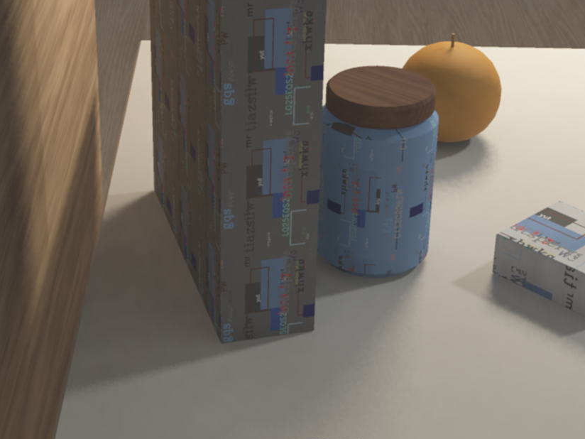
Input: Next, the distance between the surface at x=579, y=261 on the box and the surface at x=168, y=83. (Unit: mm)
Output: From the surface at x=579, y=261 on the box to the surface at x=168, y=83 it is 279mm.
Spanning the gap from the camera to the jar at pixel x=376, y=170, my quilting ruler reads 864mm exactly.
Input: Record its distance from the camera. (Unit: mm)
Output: The jar at pixel x=376, y=170 is at a depth of 864mm.
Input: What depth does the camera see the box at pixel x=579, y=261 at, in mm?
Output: The range from the camera to the box at pixel x=579, y=261 is 874mm.
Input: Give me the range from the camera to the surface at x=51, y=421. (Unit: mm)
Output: The depth at the surface at x=51, y=421 is 1026mm.
